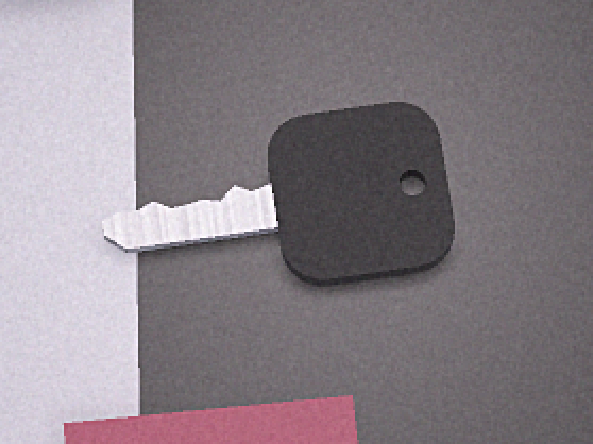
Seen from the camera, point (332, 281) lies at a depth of 0.756m.
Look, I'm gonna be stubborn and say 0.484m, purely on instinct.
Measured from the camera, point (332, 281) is 0.756m away.
